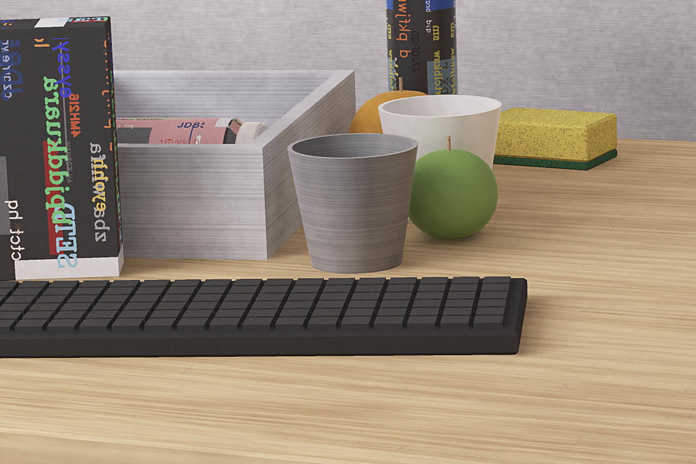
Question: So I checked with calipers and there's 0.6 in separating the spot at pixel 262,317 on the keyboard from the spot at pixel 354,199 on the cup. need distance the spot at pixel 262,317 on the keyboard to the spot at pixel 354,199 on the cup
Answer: Roughly 0.6 ft. The 0.6 in figure must have the wrong number or unit.

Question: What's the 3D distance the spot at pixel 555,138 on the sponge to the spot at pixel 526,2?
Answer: 1.4 ft.

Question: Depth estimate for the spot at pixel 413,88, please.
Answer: 7 ft.

